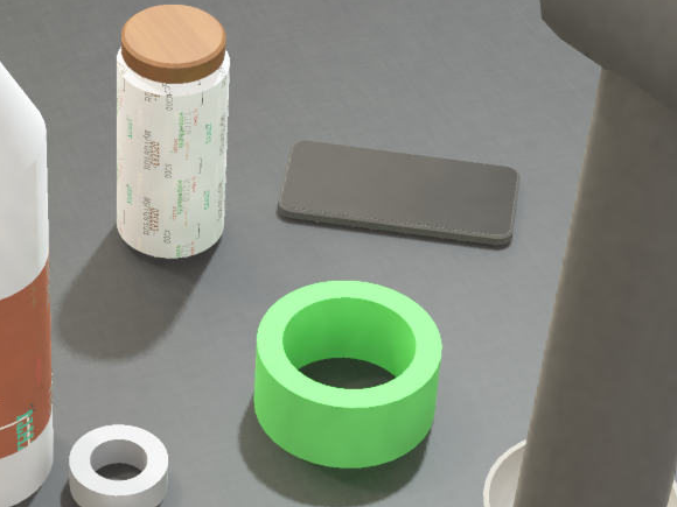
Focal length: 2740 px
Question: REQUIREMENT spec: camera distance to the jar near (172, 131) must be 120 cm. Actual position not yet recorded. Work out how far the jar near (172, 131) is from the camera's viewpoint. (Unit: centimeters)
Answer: about 159.2 centimeters

